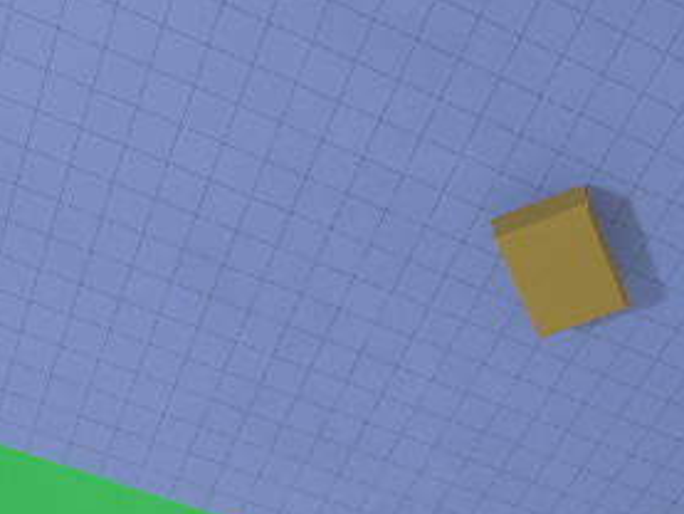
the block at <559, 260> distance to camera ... 12.9 inches
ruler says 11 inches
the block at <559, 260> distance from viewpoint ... 11 inches
